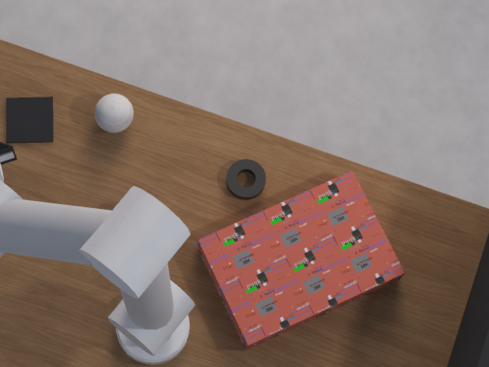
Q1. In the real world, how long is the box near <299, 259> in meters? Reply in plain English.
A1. It's about 0.29 m long.

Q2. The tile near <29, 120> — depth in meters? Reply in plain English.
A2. That's 2.25 m.

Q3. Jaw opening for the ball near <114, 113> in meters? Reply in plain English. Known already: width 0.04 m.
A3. 0.04 m

